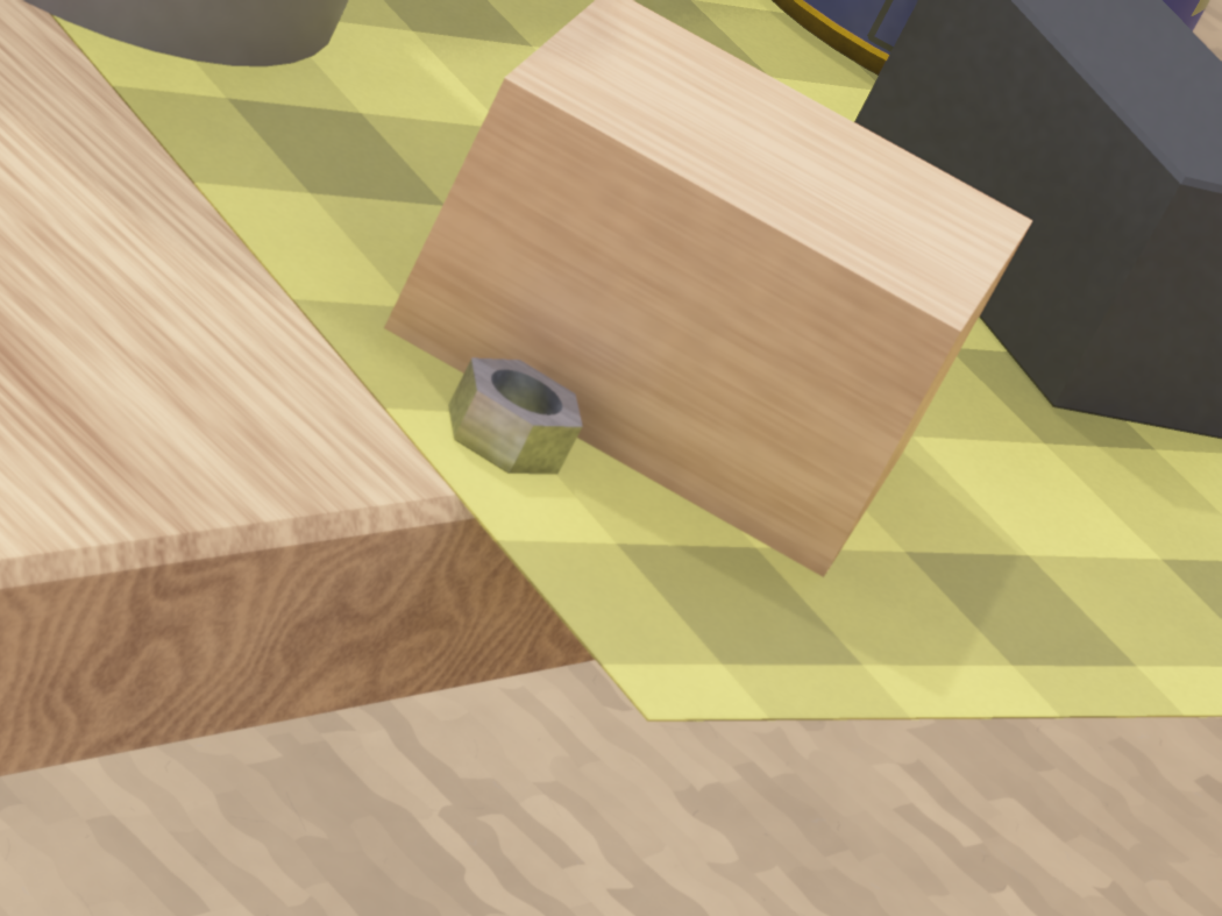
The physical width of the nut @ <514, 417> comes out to 1.4 centimetres.
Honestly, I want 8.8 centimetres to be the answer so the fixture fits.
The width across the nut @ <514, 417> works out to 1.4 centimetres.
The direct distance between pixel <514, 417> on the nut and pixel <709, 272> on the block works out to 2.8 centimetres.
